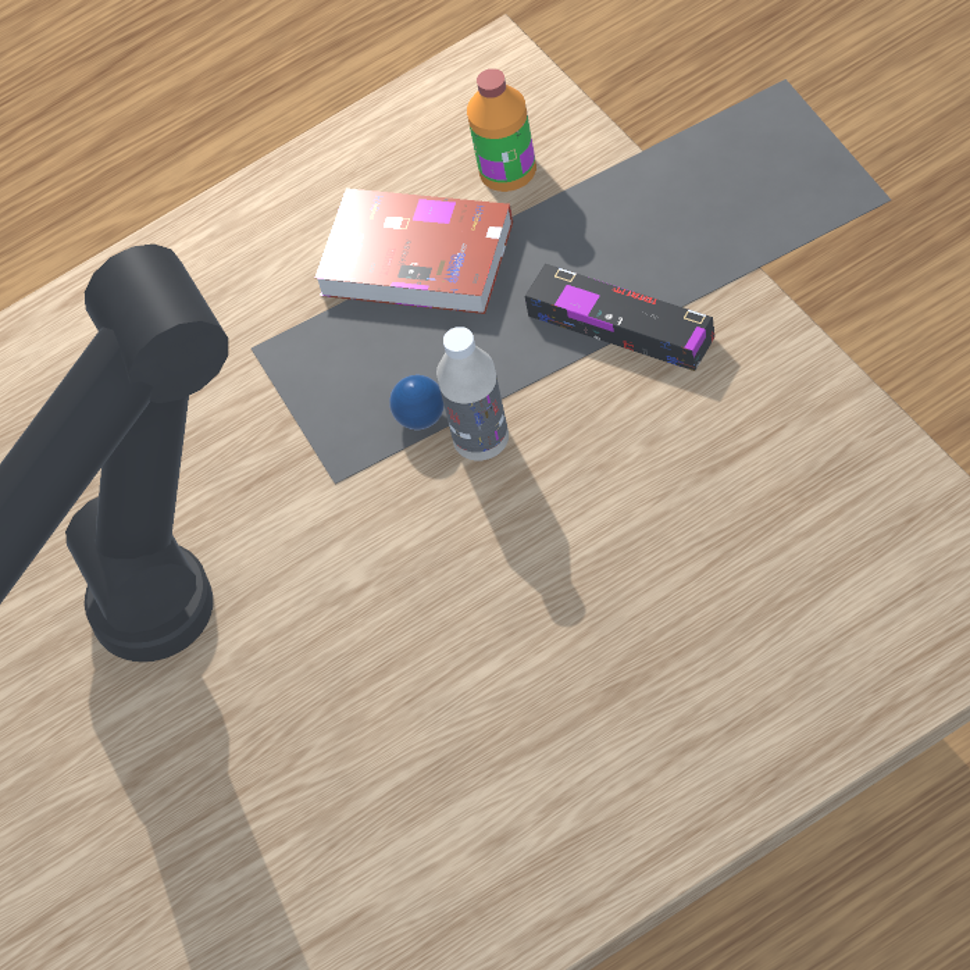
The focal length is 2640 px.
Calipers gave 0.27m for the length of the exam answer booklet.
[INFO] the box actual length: 0.2m
